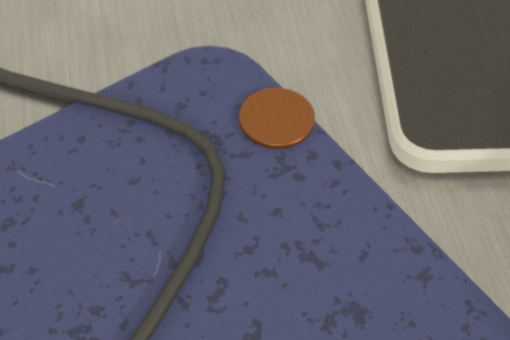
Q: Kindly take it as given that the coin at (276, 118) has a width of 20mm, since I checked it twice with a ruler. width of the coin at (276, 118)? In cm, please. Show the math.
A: Physical span ≈ 2.0 cm (as stated)
No estimate is needed, so the answer is 2.0 cm.
